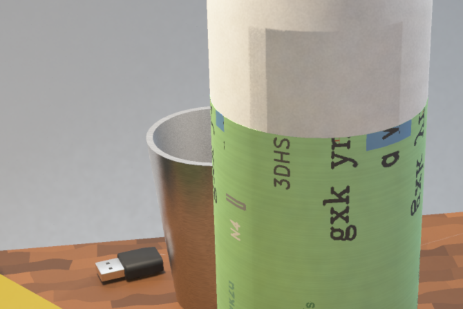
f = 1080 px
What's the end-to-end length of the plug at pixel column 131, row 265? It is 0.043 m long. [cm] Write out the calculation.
Physical size = 4.3 cm, as given
So the length is 4.3 cm.
